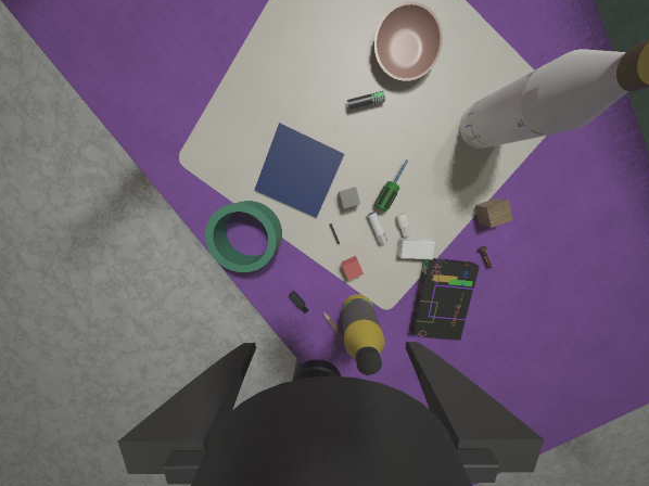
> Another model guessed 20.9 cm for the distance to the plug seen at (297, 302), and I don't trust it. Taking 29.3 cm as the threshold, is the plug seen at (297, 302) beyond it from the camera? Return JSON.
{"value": true}
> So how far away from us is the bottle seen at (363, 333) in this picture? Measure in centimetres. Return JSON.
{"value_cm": 33}
